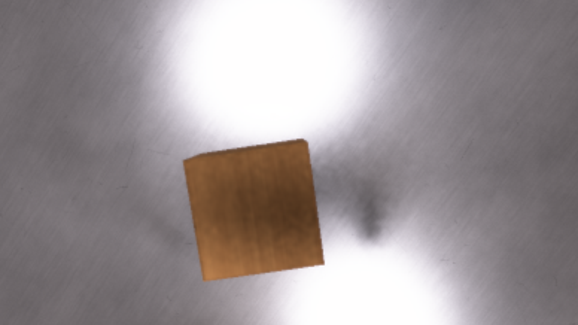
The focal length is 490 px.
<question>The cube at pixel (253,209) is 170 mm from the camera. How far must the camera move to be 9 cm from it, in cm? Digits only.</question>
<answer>8</answer>
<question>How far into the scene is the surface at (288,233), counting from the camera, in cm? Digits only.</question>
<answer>17.1</answer>
